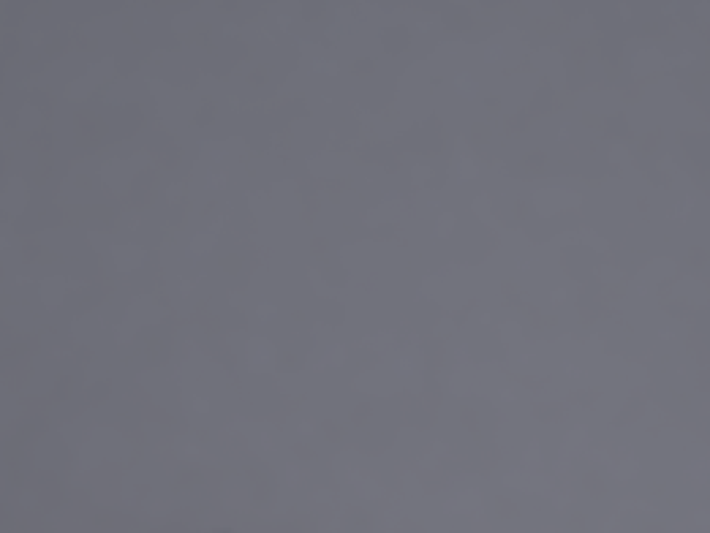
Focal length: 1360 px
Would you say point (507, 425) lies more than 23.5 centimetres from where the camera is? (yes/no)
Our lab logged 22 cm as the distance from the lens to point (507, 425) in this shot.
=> no
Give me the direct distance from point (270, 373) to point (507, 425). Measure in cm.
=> 4
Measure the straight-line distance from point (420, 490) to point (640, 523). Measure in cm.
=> 3.7
